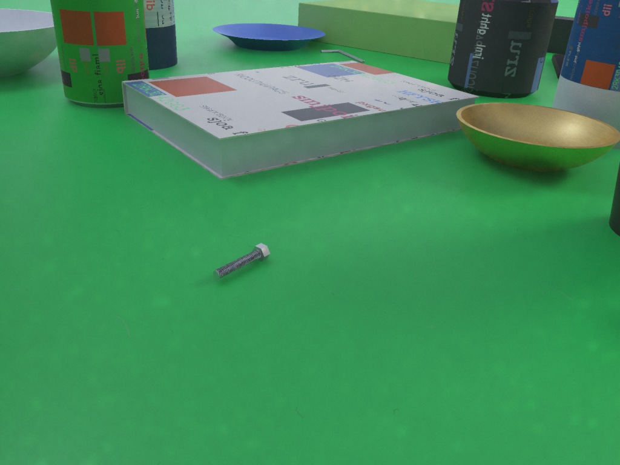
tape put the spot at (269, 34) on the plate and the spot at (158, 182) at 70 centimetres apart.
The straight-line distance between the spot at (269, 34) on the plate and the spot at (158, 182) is 70 centimetres.
